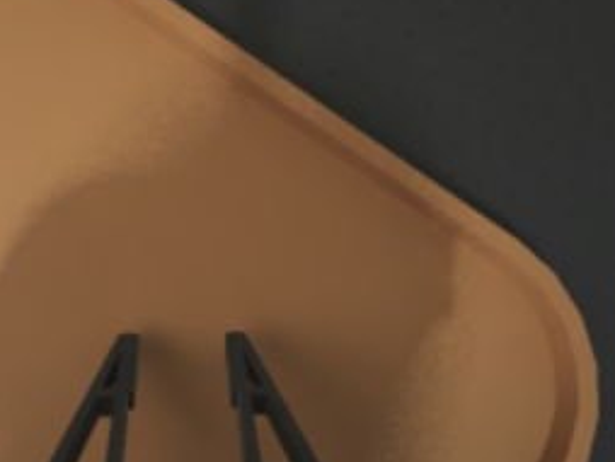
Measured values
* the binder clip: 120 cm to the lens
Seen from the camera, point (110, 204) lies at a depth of 16 cm.
